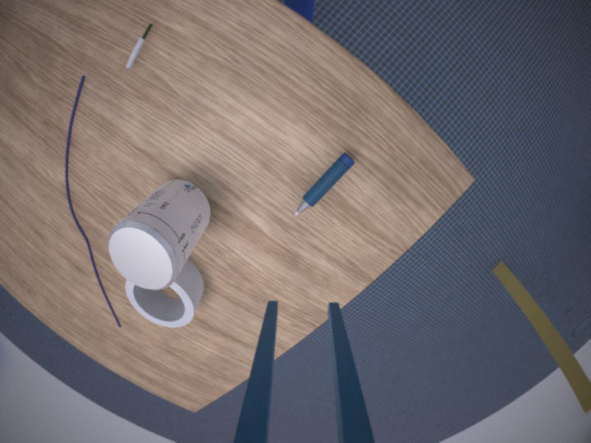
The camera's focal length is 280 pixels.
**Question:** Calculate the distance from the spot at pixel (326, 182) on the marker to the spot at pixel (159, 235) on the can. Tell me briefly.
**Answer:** Straight line: 16.7 cm.

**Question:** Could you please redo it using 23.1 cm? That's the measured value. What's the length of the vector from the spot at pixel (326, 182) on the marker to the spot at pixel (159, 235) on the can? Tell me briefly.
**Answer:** No need to estimate: it's 23.1 cm.

